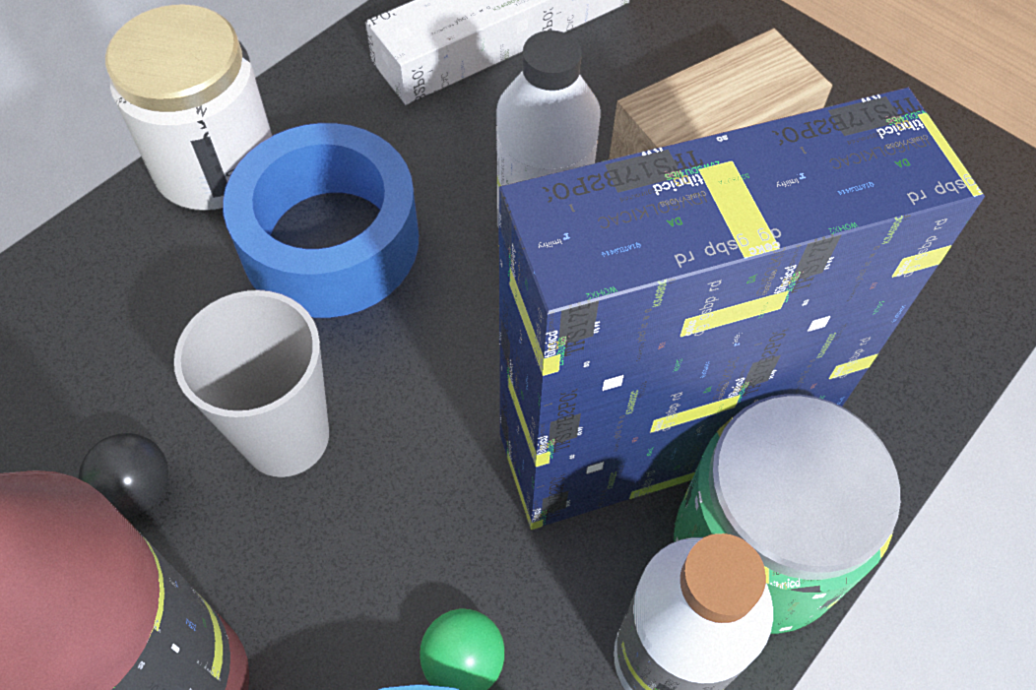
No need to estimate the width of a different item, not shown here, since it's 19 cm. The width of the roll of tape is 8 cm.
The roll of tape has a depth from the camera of 47.4 cm.
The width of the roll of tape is 8 cm.
